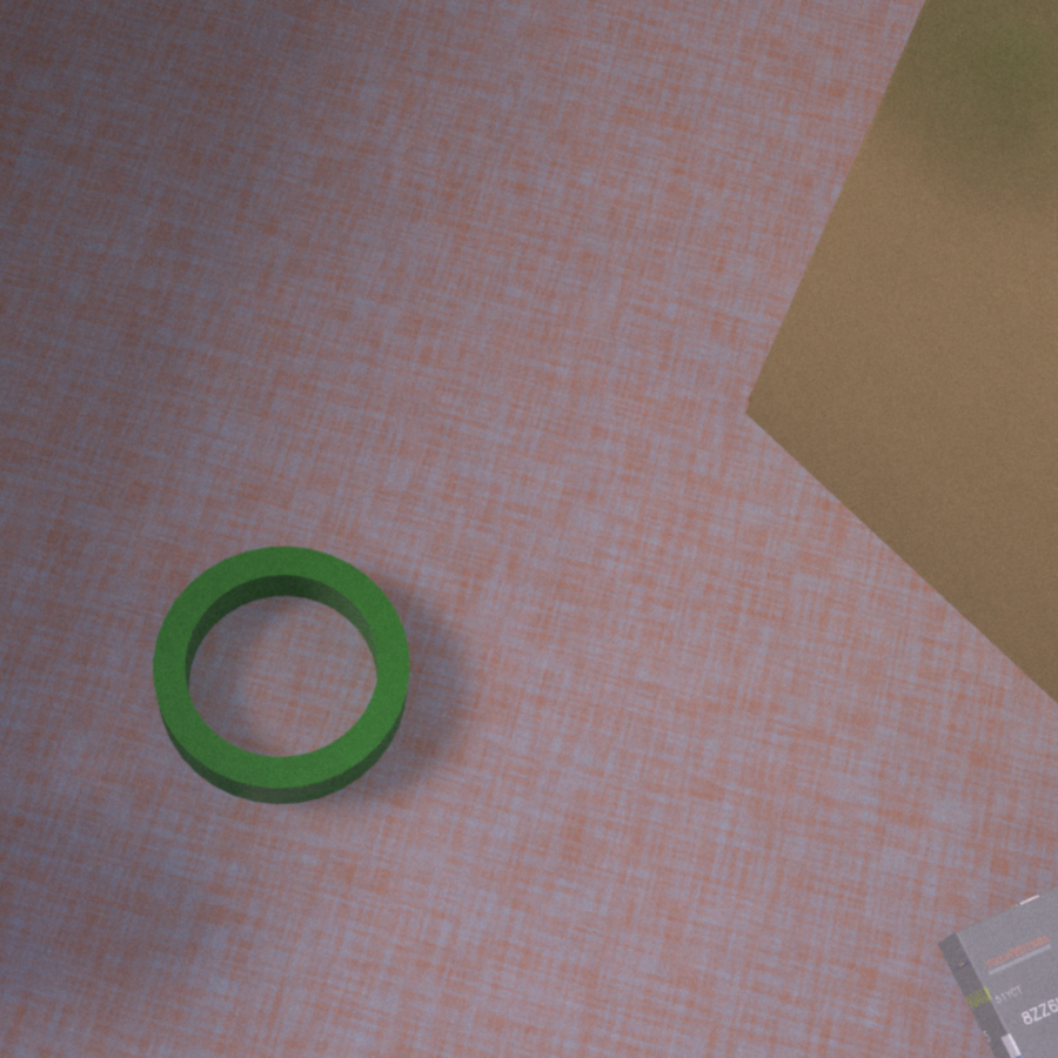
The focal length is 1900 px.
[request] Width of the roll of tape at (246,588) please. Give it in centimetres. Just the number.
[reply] 10
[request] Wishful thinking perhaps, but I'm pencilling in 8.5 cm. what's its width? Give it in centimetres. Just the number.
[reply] 10
